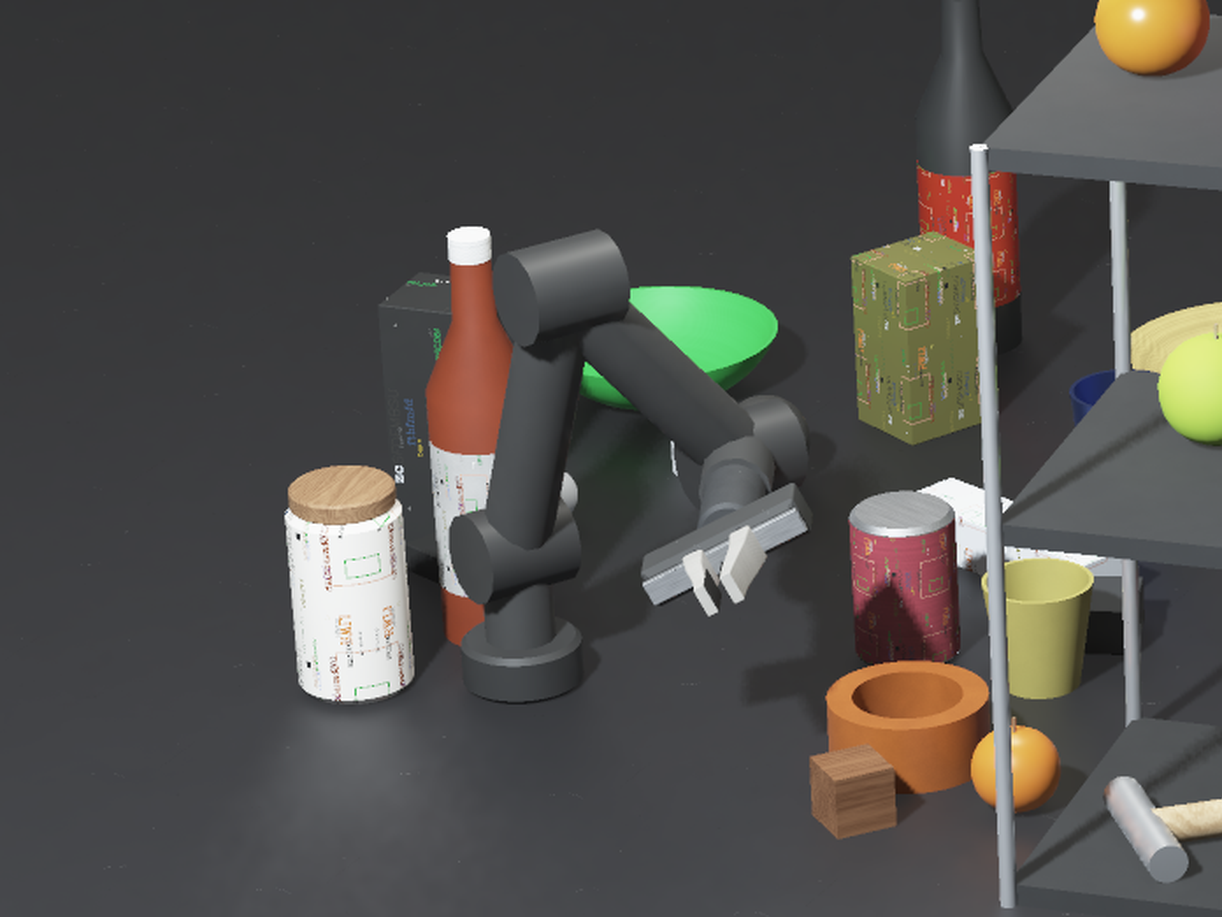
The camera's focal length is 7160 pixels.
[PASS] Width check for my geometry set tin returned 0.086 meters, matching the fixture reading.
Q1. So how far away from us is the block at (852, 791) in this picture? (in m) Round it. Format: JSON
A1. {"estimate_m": 4.8}

